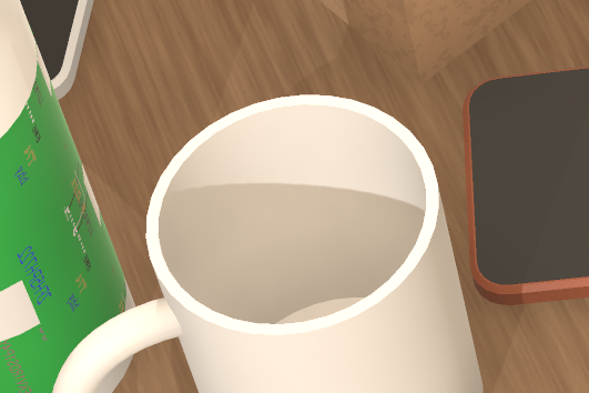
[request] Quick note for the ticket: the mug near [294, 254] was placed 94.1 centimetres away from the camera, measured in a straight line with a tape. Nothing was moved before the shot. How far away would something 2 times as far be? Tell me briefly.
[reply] That would be 188.2 centimetres.
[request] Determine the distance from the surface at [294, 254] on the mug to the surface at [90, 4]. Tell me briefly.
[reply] I get 16.2 centimetres.
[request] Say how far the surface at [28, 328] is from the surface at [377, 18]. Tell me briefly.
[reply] I get 17.6 centimetres.
